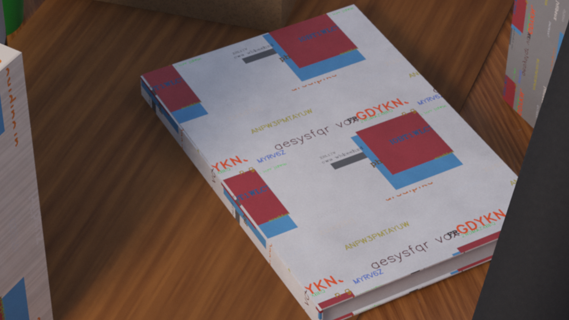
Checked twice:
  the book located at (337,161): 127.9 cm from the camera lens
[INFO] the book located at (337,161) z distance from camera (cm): 127.9
